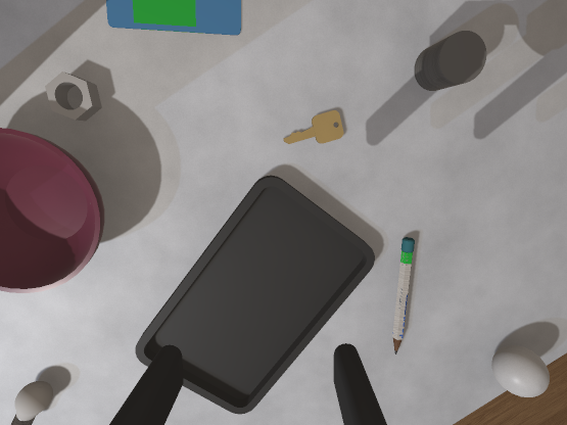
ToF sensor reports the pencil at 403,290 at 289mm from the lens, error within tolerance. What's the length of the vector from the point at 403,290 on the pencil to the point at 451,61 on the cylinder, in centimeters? 18.9 cm
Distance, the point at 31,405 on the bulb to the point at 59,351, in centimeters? 4.2 cm
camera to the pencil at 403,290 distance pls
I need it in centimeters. 28.9 cm
